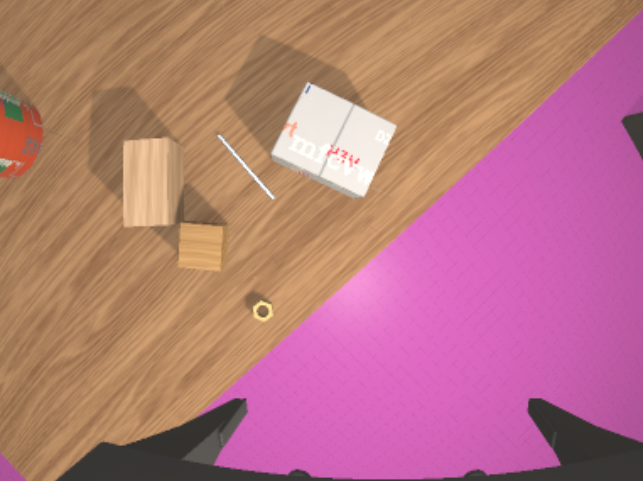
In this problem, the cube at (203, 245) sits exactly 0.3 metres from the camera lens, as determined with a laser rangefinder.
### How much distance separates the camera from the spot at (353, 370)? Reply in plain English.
That's 1.299 metres.

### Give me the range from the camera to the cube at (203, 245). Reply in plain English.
You said it's 0.3 metres.

